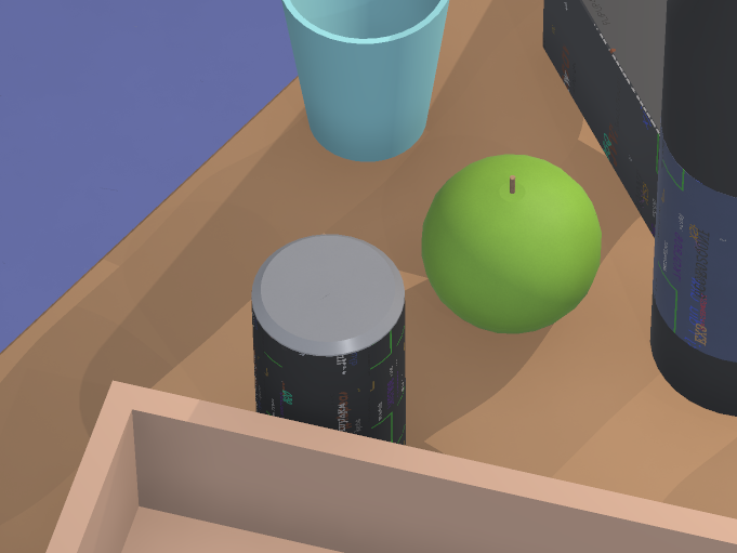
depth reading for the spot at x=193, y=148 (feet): 12.6
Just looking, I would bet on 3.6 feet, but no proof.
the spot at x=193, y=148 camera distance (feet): 12.6
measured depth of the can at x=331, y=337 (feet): 7.9
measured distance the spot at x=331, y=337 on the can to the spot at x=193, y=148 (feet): 4.7
